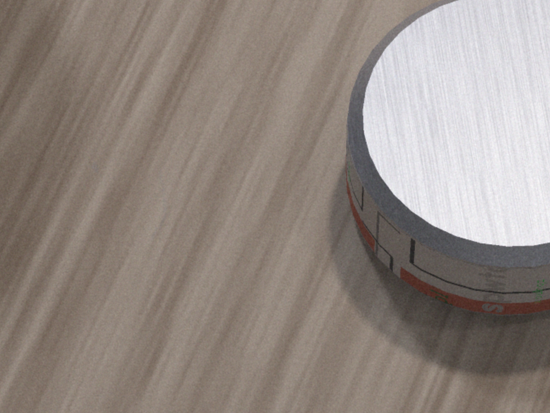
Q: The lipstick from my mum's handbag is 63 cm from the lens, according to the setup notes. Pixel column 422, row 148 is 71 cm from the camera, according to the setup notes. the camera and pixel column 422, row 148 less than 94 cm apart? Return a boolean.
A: true
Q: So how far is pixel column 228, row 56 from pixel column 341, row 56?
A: 3 cm
